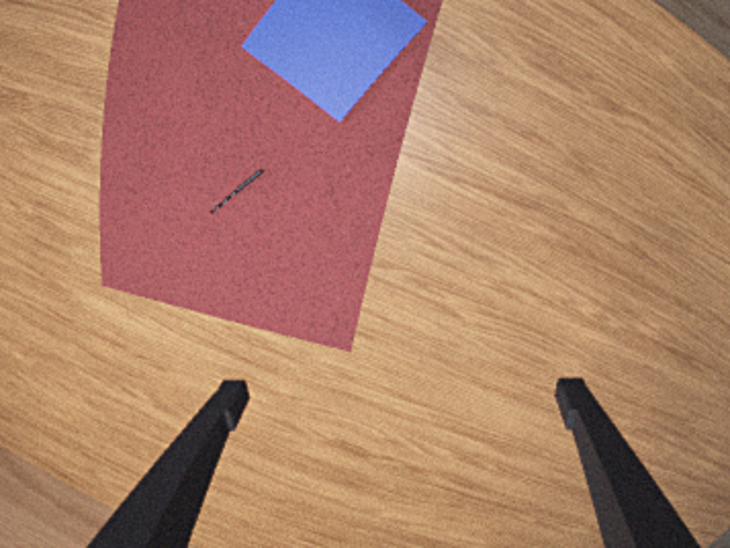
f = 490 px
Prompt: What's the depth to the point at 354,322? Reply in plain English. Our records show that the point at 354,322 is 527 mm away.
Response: The distance from the camera to the point at 354,322 is 527 mm.

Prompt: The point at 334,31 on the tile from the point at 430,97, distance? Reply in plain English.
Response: A string stretched from the point at 334,31 on the tile to the point at 430,97 would measure 106 mm.

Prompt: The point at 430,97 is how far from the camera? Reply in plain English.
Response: The depth at the point at 430,97 is 423 mm.

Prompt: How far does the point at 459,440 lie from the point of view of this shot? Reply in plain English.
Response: The distance from the camera to the point at 459,440 is 578 mm.

